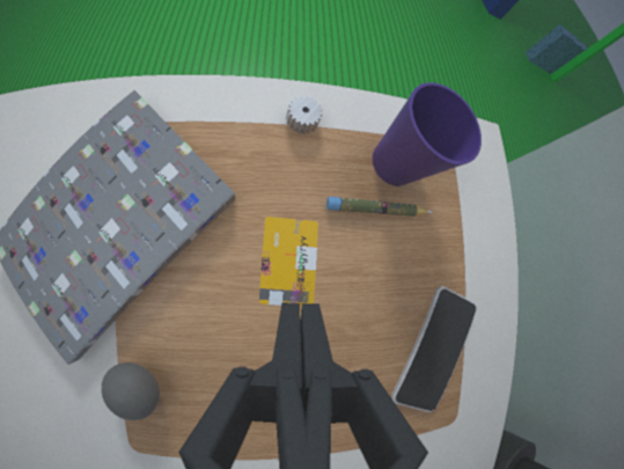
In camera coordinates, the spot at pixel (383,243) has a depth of 0.32 m.
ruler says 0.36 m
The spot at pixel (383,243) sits 0.36 m from the camera.
